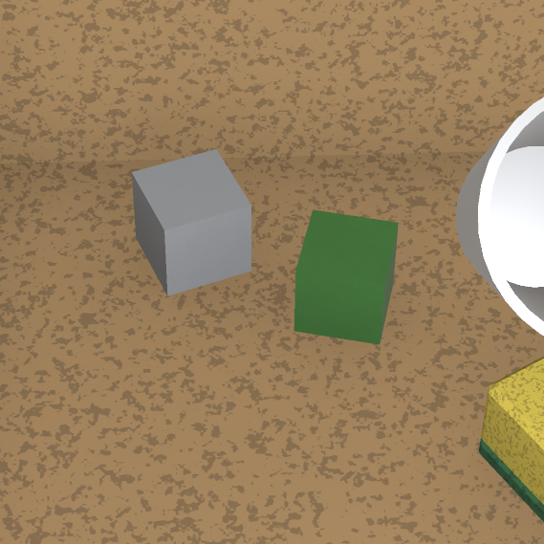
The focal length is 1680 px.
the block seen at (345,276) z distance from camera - 53.3 centimeters
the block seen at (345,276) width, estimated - 3.1 centimeters
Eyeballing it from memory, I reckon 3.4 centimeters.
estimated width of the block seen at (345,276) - 3.1 centimeters
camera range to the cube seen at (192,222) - 54.6 centimeters
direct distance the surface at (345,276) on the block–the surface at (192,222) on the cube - 5.4 centimeters
